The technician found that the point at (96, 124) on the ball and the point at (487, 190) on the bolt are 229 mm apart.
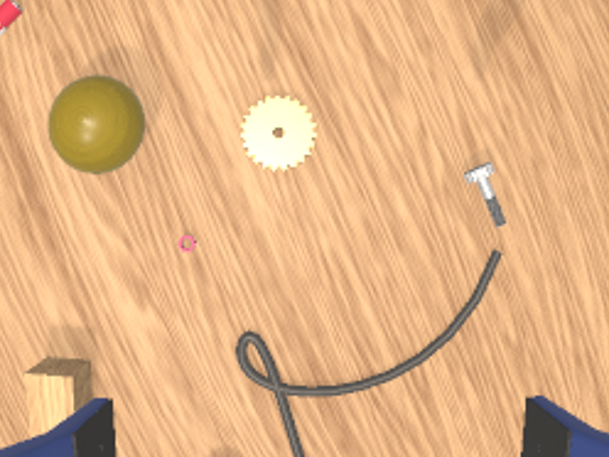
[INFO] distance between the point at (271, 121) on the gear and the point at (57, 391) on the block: 203 mm
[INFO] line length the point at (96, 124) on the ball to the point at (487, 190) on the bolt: 229 mm
